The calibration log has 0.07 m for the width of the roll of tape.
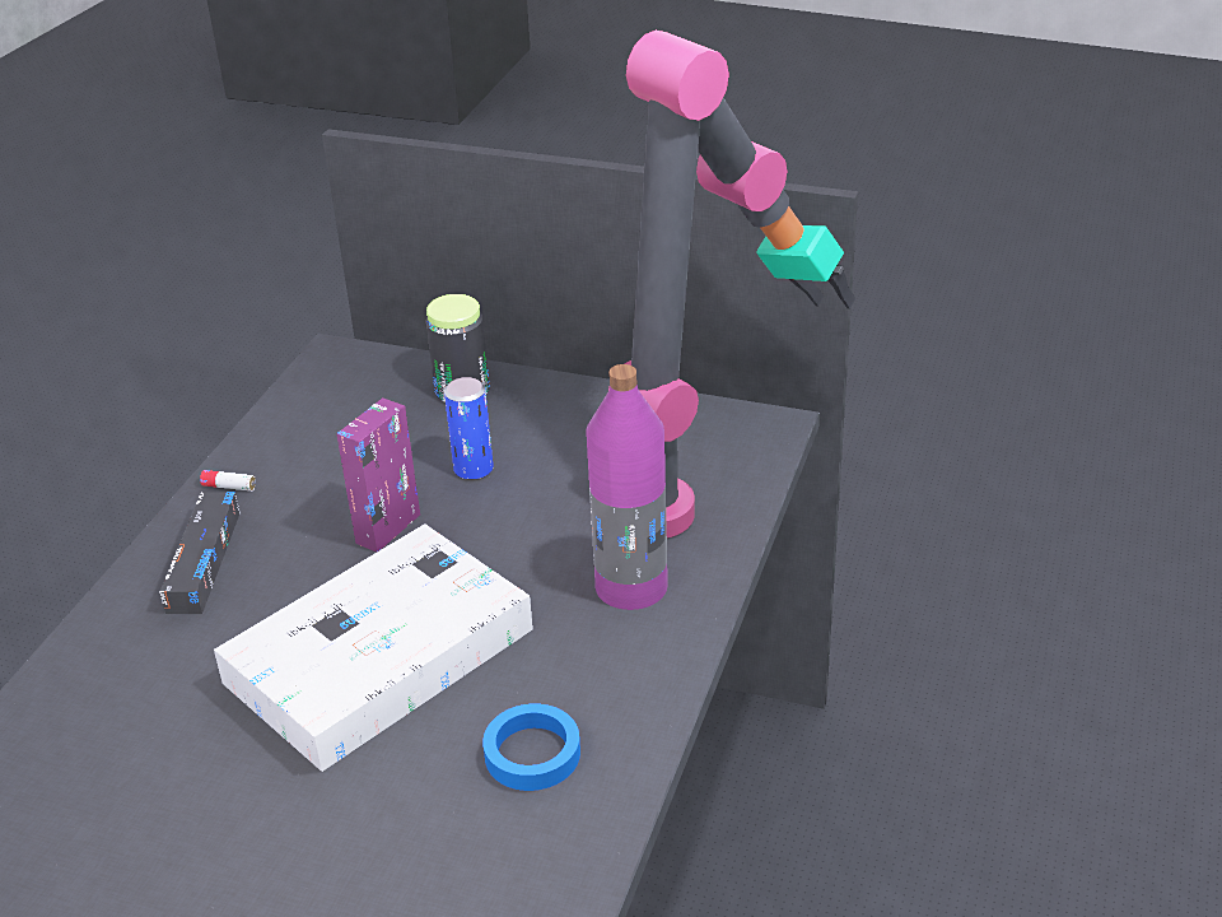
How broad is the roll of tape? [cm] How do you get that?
True size ≈ 7.0 cm (given)
There's nothing to calculate: the width is 7.0 cm.
